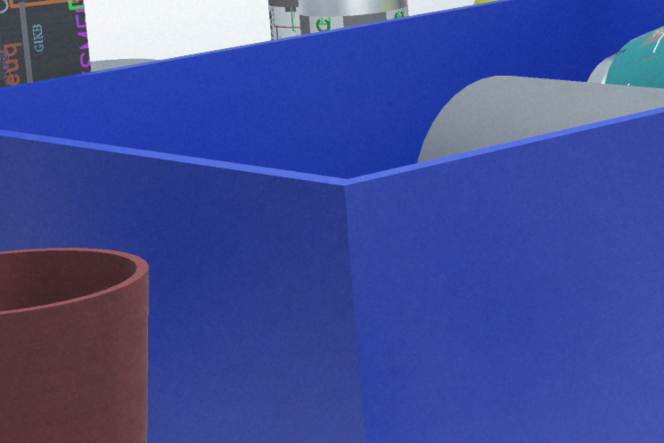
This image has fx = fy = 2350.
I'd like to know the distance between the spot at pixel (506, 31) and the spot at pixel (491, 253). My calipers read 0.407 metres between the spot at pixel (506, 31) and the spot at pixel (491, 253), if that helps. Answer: 0.407 metres
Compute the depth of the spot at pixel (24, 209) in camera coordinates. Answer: about 0.822 metres
